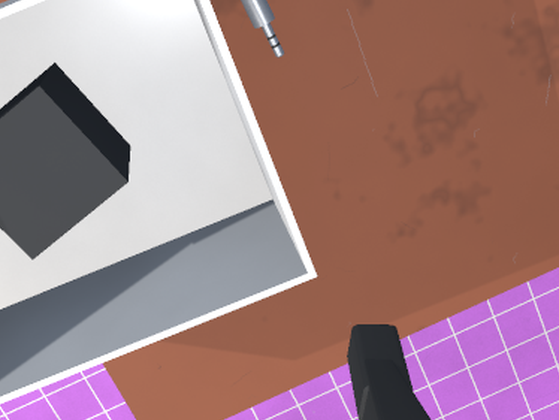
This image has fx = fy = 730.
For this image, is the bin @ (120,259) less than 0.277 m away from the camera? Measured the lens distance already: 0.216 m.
Yes
